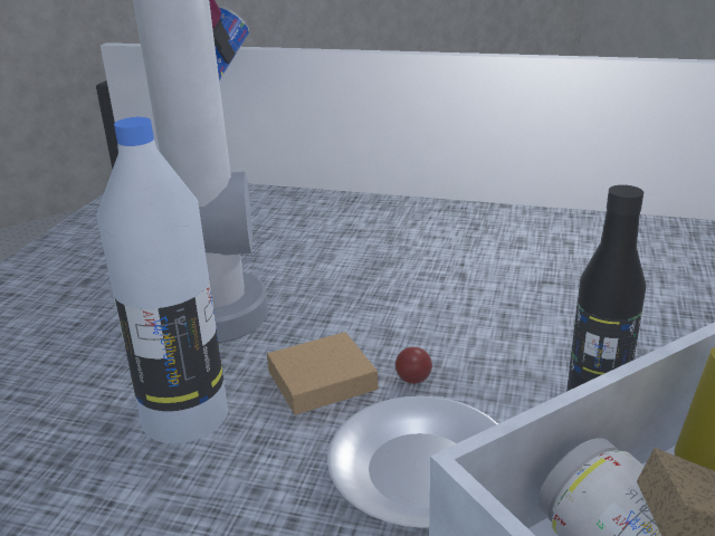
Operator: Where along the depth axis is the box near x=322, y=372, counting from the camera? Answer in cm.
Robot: 79.4
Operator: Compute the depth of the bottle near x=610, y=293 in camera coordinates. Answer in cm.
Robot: 69.1
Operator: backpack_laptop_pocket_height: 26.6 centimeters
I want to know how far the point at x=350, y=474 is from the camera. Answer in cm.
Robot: 67.9
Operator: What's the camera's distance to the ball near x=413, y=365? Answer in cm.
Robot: 79
